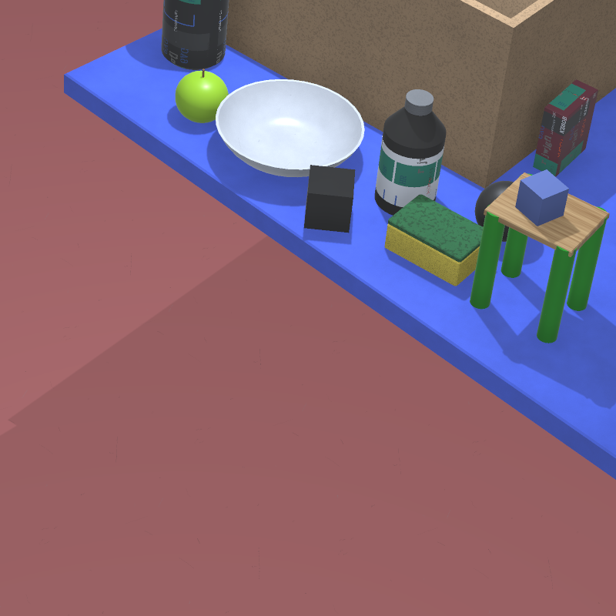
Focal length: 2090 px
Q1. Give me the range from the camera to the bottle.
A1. about 2.25 metres

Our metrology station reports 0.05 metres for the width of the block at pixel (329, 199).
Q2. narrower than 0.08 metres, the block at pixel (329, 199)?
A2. yep

